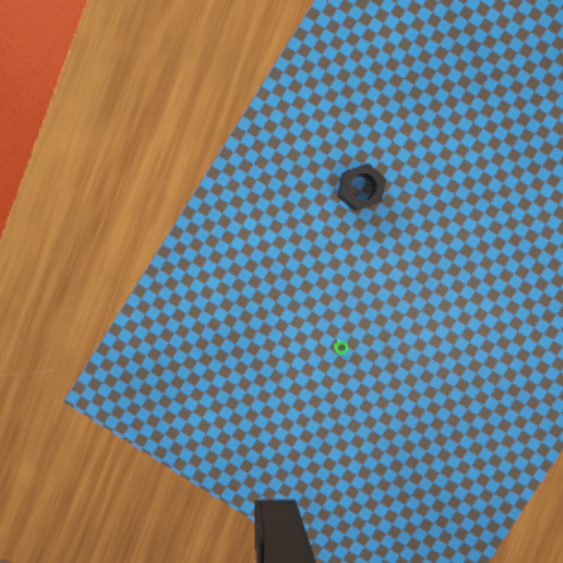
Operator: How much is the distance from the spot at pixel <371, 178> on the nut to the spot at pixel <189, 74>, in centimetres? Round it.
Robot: 17
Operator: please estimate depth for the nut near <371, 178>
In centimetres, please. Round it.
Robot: 41
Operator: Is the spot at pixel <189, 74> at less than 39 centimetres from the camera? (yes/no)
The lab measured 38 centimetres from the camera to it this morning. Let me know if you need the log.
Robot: Yes
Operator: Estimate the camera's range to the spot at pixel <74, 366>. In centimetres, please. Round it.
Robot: 39
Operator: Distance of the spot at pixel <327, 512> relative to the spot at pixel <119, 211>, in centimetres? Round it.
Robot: 28
